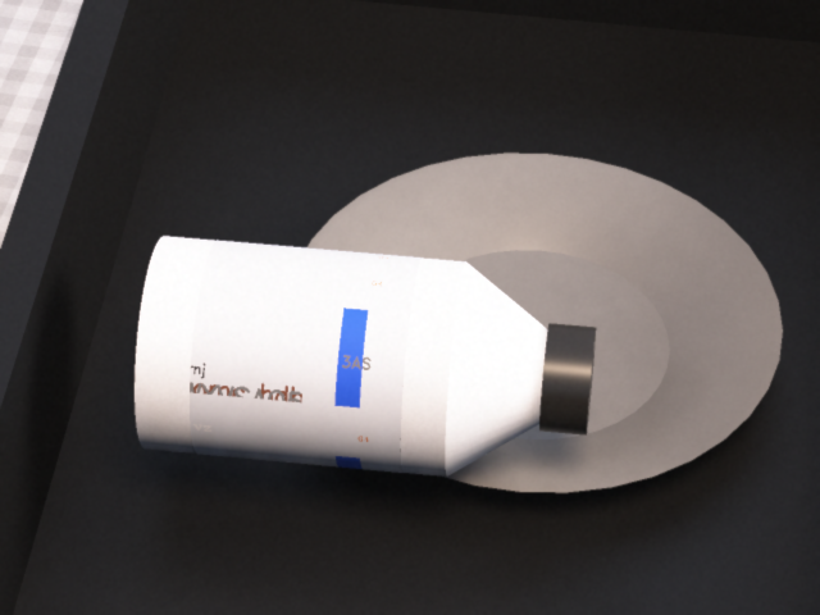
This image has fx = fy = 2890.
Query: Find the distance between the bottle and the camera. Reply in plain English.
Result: Estimated at 77.3 cm.
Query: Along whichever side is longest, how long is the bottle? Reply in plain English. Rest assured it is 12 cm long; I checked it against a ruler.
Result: 12 cm end to end.
